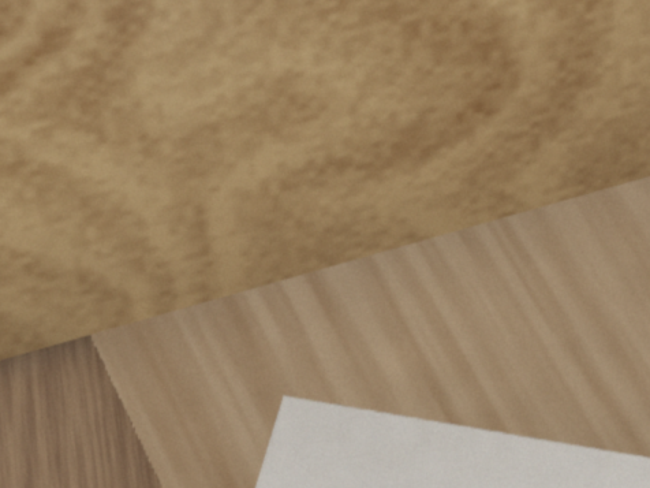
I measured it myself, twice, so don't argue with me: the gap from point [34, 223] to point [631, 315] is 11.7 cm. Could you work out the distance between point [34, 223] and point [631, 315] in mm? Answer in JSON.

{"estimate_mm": 117}

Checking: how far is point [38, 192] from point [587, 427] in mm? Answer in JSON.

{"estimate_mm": 112}

